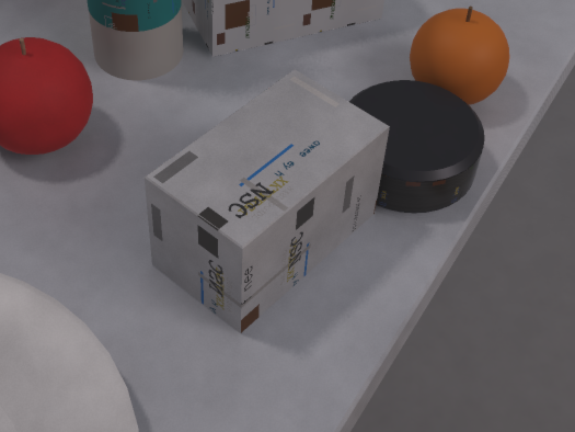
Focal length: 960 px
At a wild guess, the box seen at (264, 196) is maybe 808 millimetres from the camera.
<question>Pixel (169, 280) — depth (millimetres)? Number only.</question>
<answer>525</answer>
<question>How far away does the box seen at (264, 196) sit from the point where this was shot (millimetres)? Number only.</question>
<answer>472</answer>
